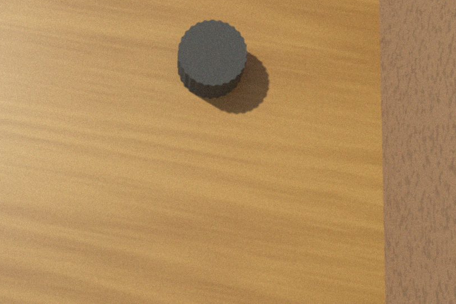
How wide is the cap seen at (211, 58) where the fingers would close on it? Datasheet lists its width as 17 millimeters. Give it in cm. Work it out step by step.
Real span = 1.7 cm (from the question)
No estimate is needed, so the answer is 1.7 cm.
